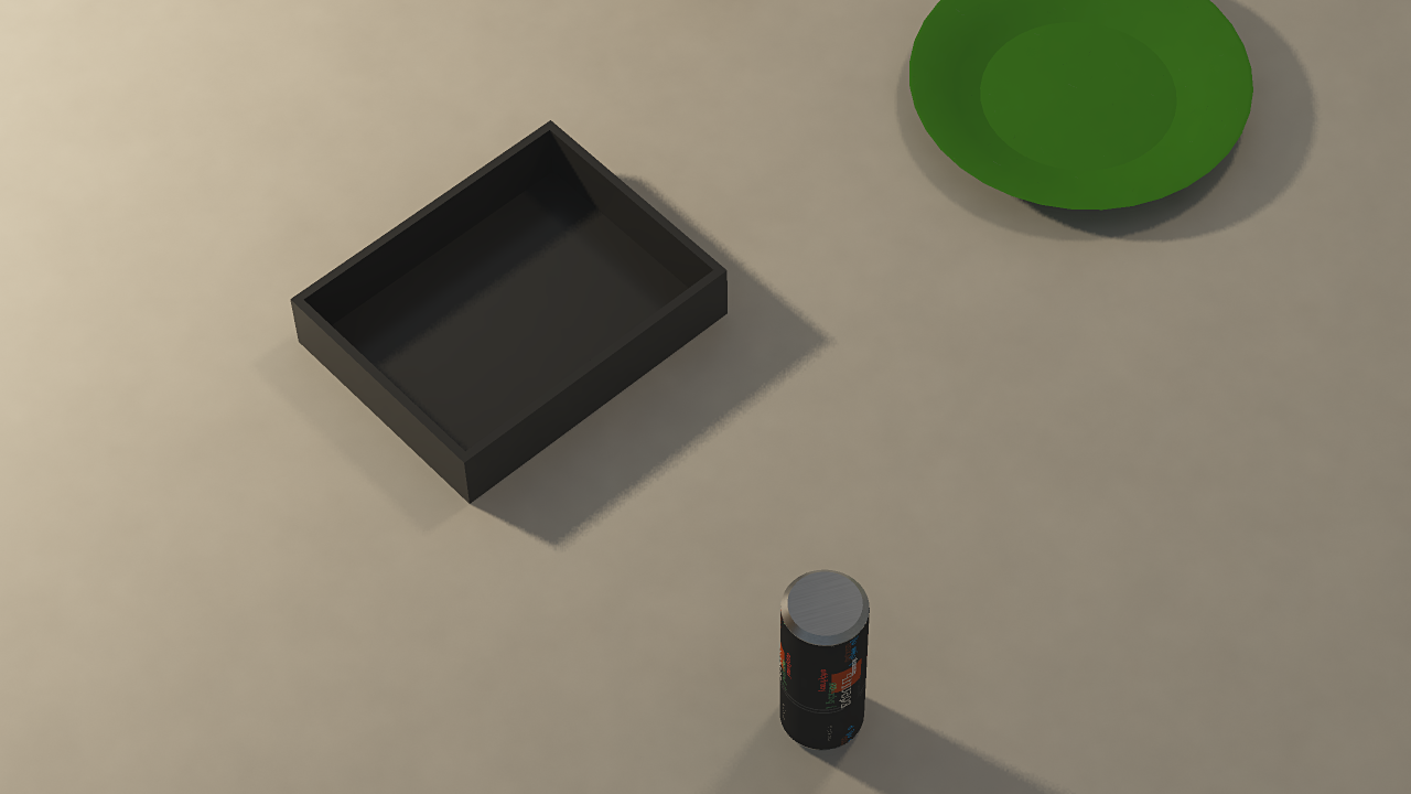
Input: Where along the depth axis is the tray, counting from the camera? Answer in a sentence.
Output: Seen from the camera, the tray lies at a depth of 221 cm.
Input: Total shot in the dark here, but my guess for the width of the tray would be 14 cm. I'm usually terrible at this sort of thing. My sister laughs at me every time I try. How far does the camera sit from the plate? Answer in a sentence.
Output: The camera depth at the plate is 231 cm.
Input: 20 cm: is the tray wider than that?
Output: Yes
